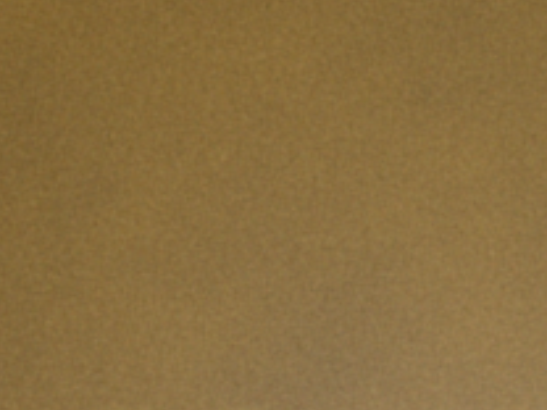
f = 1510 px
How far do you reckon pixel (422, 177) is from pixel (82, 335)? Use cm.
approx. 5.9 centimeters
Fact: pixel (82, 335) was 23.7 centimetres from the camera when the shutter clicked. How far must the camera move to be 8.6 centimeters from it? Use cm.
15.1 centimeters
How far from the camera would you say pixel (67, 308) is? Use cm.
approx. 23.5 centimeters
